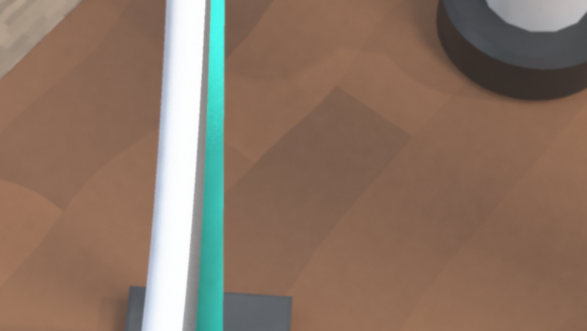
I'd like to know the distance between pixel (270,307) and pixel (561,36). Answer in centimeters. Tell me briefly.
Just about 20.4 cm.
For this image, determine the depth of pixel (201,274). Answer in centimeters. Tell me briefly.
Roughly 74 cm.
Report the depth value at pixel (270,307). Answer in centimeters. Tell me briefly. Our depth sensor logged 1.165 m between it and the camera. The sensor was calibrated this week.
Based on your figure, 116.5 cm.
